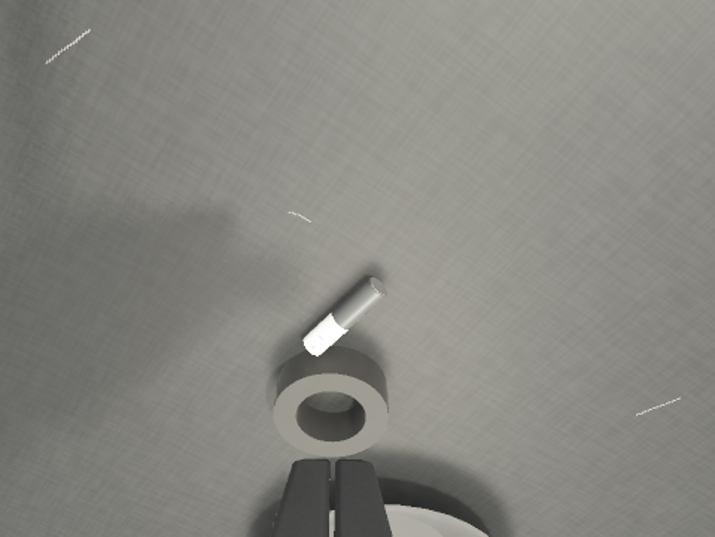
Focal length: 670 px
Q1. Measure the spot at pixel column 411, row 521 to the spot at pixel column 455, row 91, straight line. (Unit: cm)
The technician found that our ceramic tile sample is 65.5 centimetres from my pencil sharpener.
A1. 23.8 centimetres

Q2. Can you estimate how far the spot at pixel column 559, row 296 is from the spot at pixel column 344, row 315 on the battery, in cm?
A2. 9.3 centimetres

